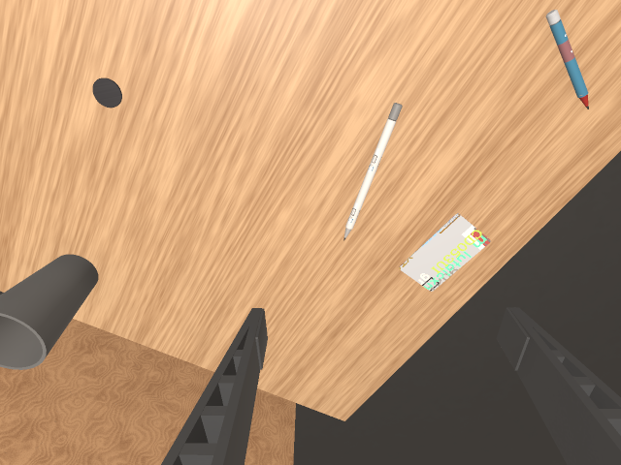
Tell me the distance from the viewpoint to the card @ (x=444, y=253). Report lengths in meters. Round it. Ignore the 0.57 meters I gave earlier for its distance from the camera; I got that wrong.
Depth: 0.38 meters.

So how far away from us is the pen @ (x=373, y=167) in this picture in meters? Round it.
Looks like 0.32 meters.

